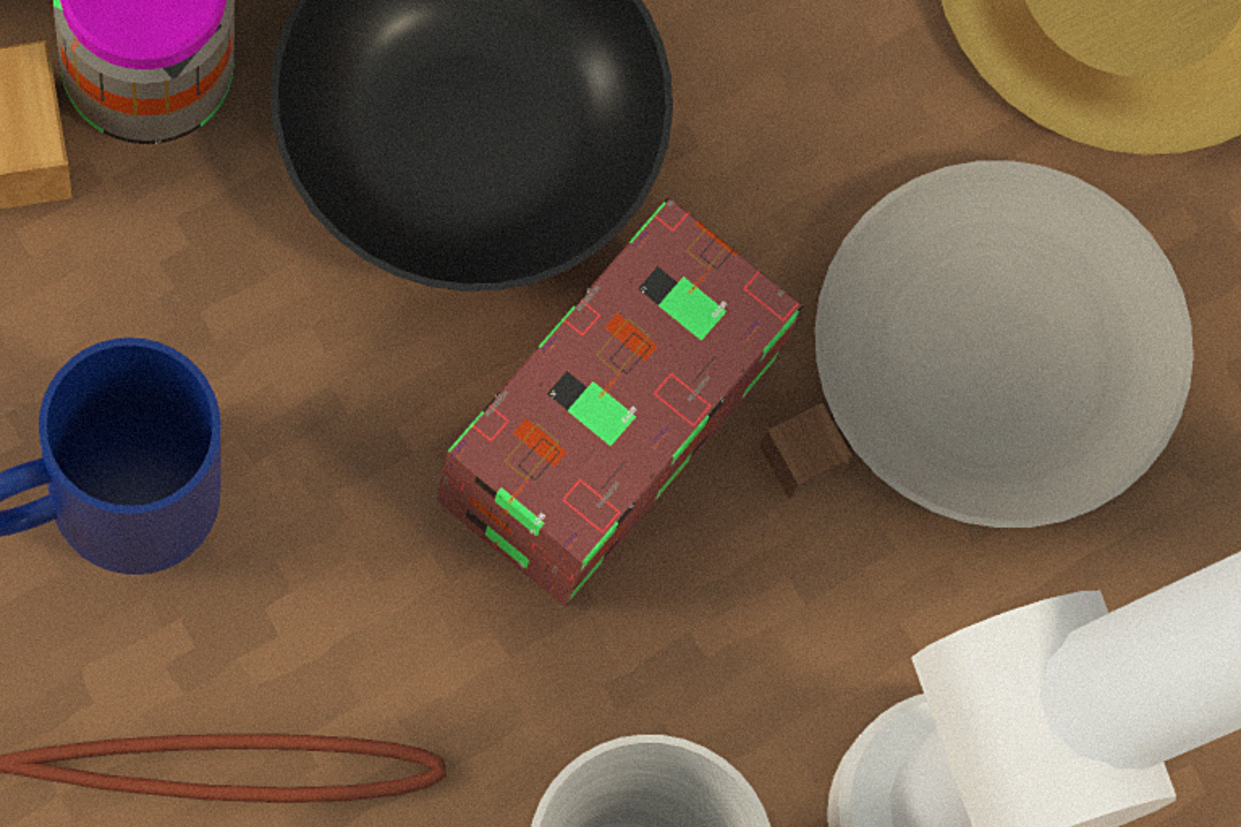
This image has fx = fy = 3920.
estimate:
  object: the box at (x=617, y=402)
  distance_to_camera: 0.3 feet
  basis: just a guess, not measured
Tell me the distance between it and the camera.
4.8 feet.

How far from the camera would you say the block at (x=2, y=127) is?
5 feet.

